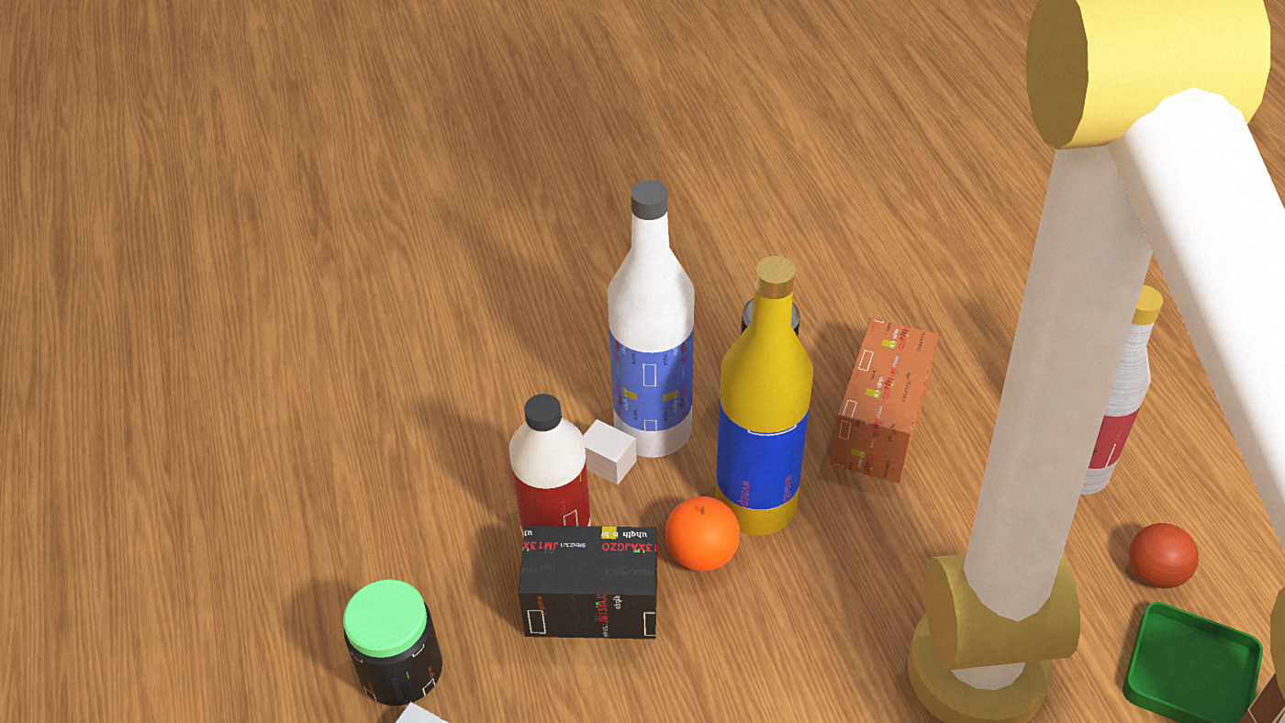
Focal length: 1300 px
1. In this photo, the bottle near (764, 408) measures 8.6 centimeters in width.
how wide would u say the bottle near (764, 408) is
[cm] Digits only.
8.6
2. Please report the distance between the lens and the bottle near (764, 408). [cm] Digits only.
123.3
